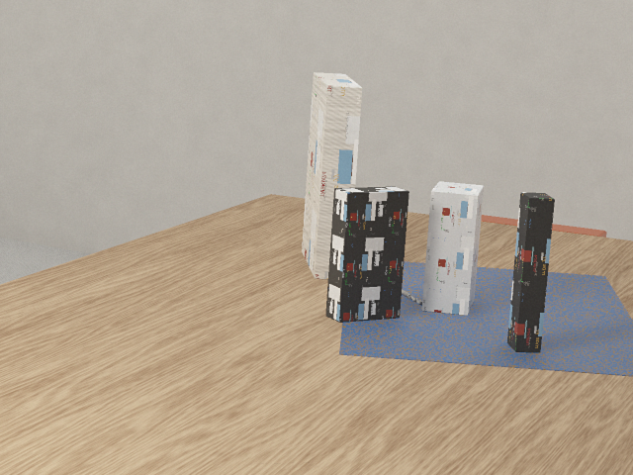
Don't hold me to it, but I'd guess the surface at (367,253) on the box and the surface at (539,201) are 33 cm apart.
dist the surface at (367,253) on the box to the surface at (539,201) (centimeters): 26
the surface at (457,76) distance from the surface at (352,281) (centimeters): 364
